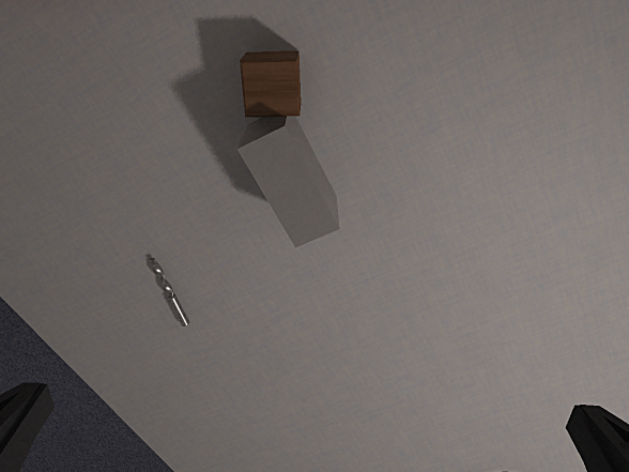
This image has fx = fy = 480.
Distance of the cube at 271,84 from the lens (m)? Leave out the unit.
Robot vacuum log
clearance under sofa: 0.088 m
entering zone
0.29
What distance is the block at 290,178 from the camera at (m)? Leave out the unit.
0.301
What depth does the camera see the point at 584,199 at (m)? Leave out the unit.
0.366
